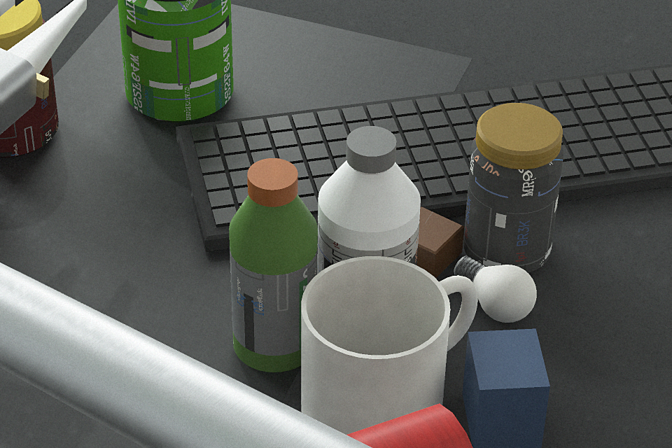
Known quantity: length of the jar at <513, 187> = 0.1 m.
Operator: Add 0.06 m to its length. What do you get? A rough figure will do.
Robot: It works out to 0.16 m.
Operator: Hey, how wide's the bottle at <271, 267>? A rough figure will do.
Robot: The width across the bottle at <271, 267> works out to 0.05 m.
